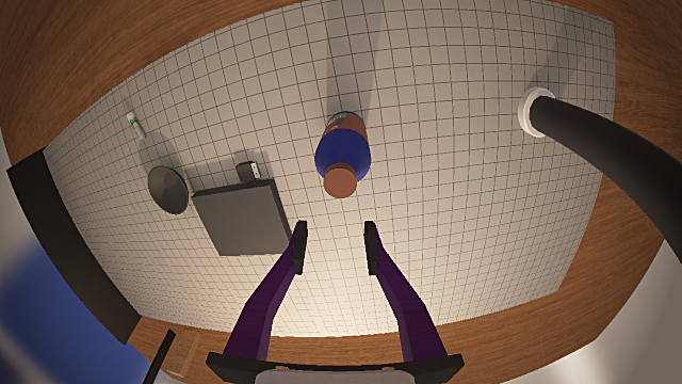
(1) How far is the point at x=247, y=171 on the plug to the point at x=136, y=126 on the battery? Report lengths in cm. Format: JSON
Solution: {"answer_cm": 27}
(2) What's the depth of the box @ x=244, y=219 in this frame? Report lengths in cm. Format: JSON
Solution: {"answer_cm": 45}
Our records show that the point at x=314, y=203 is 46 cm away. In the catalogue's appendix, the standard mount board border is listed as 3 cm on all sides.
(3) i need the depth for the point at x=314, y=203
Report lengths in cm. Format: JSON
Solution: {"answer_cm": 46}
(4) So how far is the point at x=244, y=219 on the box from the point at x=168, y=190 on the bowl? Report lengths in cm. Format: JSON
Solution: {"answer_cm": 20}
